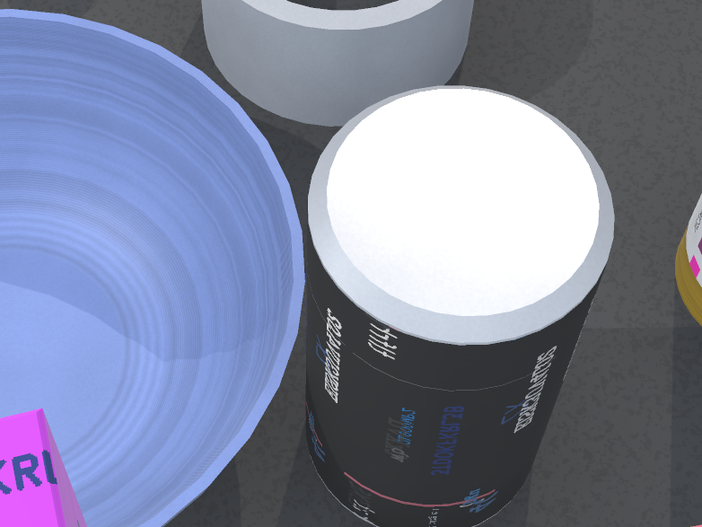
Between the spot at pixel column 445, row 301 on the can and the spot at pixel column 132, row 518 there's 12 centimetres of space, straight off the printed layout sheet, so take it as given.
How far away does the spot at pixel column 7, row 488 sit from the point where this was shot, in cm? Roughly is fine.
16 centimetres.
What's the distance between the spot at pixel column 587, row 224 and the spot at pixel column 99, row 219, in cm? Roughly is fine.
18 centimetres.
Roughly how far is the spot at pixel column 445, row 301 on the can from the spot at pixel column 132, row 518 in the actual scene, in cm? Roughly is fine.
12 centimetres.
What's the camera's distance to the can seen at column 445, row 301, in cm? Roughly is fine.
28 centimetres.
